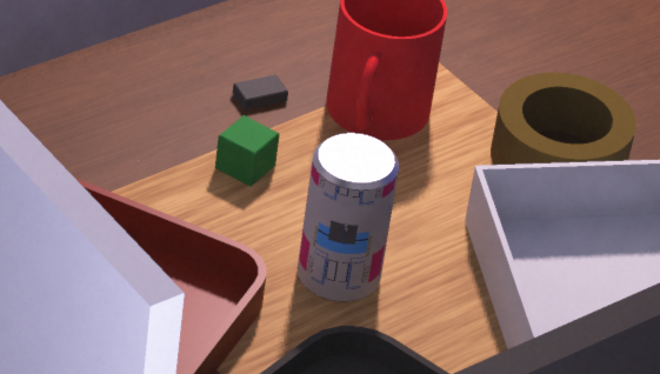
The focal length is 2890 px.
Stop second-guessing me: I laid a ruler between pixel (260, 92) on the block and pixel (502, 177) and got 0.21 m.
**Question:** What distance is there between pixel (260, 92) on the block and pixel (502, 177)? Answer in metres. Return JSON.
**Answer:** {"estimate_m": 0.21}

